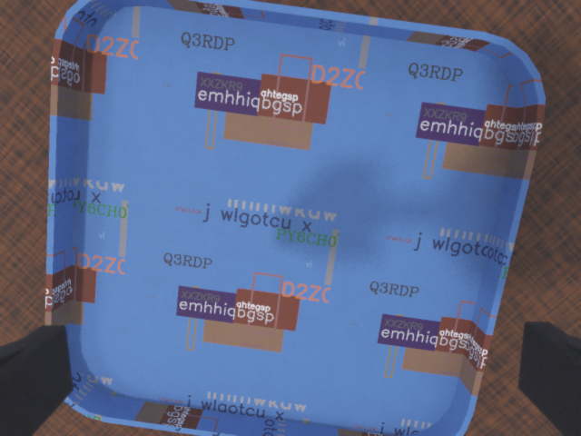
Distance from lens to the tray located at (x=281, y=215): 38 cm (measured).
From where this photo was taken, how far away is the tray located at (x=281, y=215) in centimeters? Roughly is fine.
38
